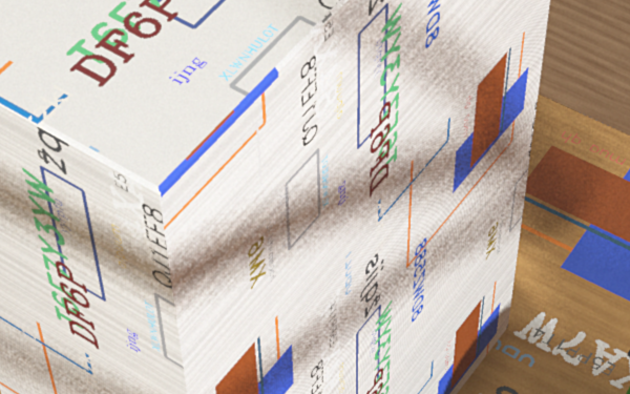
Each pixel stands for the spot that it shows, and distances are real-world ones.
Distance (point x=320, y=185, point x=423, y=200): 62 mm
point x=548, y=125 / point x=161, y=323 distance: 281 mm
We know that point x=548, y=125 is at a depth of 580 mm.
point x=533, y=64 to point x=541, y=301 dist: 124 mm
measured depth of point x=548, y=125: 580 mm
